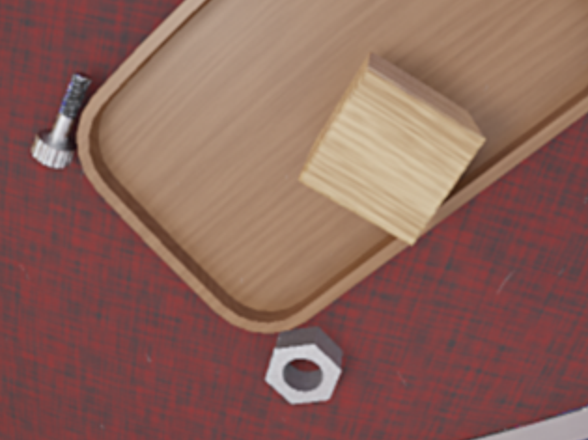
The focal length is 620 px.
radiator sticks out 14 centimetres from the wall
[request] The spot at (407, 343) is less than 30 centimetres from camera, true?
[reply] Nope.
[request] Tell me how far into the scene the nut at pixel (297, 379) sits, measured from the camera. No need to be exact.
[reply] 36 centimetres.
